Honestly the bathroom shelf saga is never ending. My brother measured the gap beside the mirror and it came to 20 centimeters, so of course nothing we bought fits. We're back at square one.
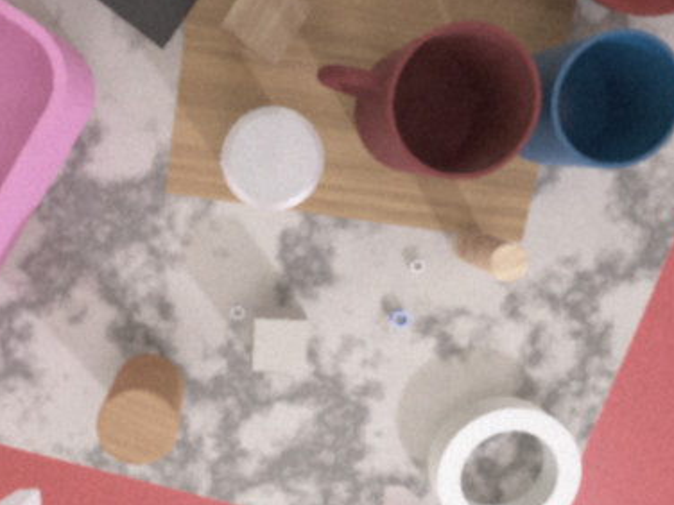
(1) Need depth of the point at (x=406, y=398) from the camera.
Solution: Roughly 51.6 centimeters.
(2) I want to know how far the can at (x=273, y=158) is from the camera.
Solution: Roughly 33.6 centimeters.
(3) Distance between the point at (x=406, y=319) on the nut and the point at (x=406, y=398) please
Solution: Roughly 6.5 centimeters.
